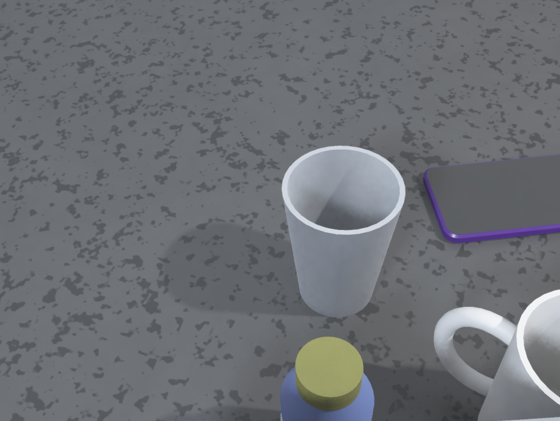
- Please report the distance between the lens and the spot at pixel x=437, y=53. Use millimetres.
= 619
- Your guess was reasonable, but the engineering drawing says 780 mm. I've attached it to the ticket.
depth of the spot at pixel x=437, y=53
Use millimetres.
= 780
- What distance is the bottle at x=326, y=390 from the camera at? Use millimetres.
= 378
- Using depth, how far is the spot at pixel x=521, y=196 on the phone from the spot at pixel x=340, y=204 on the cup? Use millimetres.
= 182
